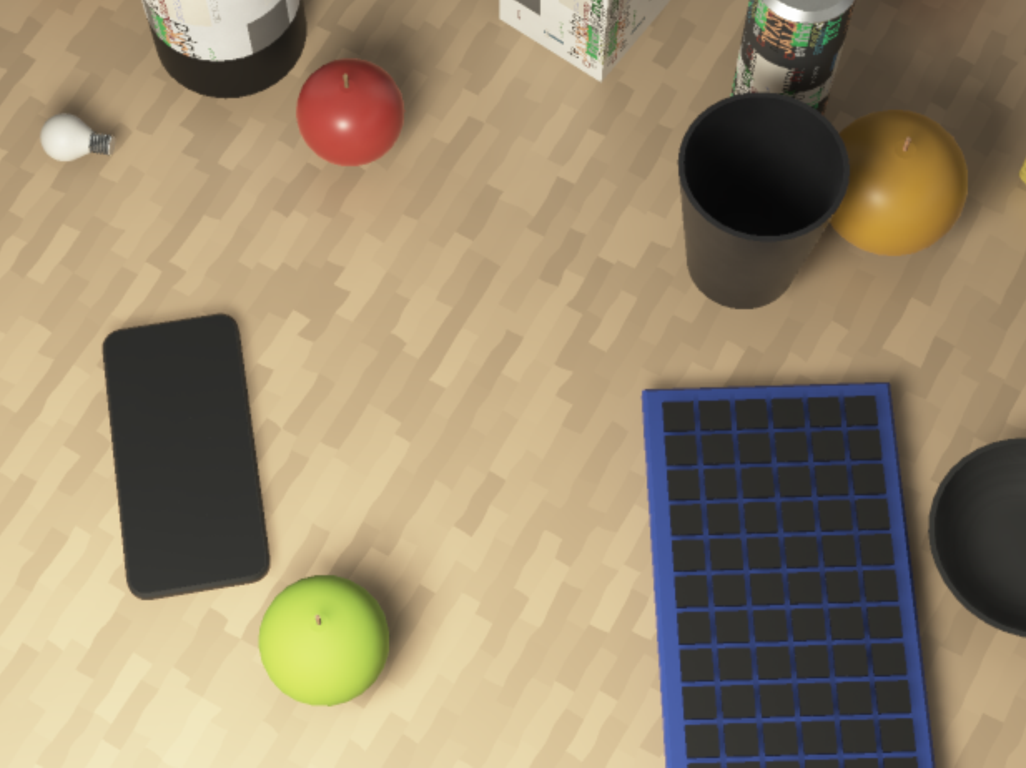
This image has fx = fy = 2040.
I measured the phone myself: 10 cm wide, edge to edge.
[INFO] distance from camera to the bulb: 155.1 cm
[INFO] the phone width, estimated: 10 cm
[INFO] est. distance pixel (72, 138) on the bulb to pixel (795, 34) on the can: 54.8 cm
